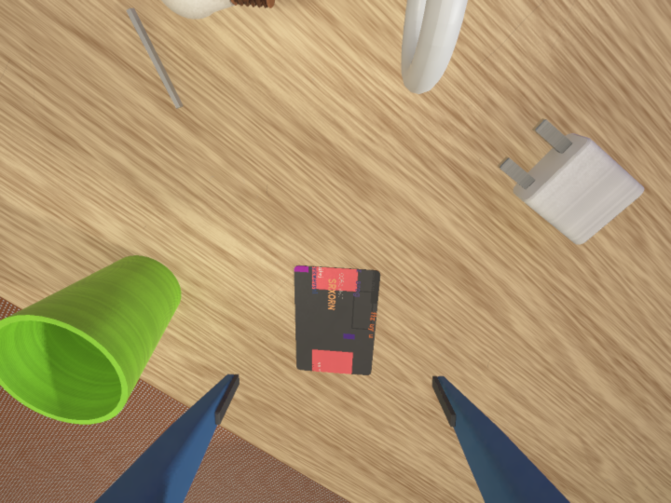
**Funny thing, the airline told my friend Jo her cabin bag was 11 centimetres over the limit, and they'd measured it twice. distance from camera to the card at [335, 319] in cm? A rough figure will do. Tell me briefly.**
It's 24 centimetres away.

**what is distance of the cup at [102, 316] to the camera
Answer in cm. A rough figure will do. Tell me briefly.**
The camera is 18 centimetres from the cup at [102, 316].

